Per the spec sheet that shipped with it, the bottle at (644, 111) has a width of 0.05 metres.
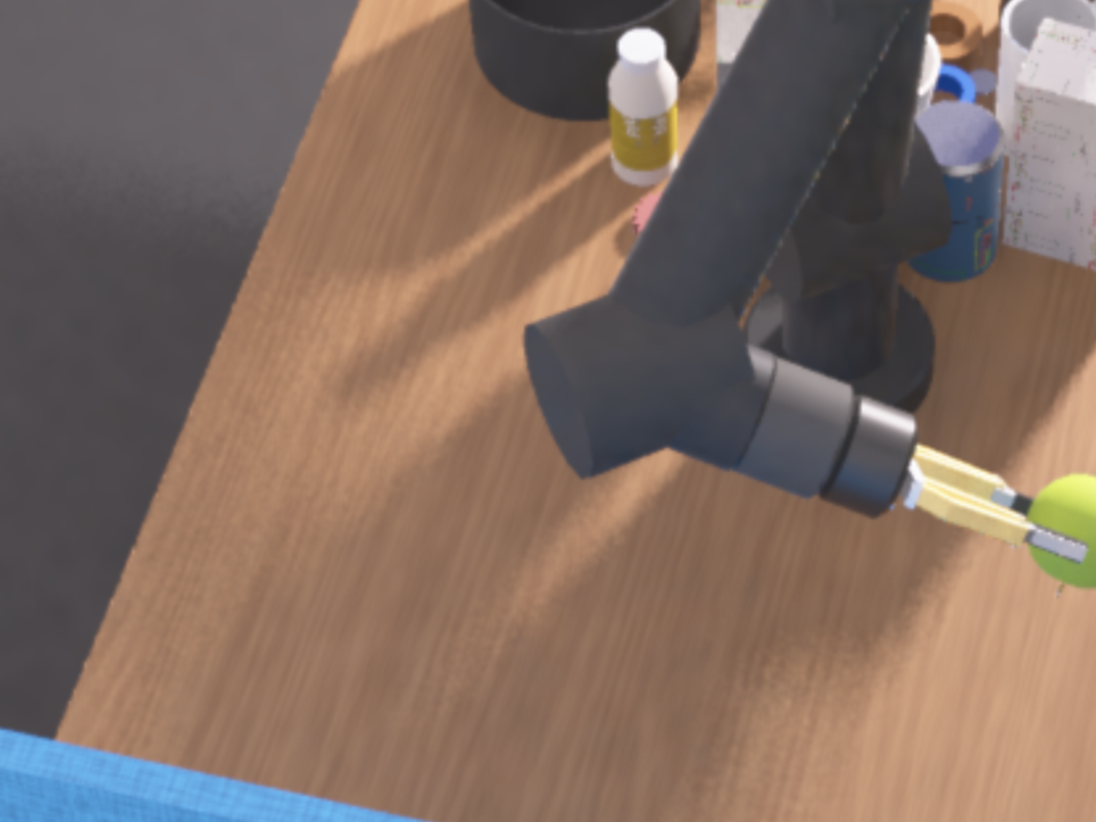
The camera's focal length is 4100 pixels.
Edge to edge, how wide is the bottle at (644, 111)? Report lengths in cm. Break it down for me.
Physical size = 5.0 cm (from the question)
No estimate is needed, so the answer is 5.0 cm.
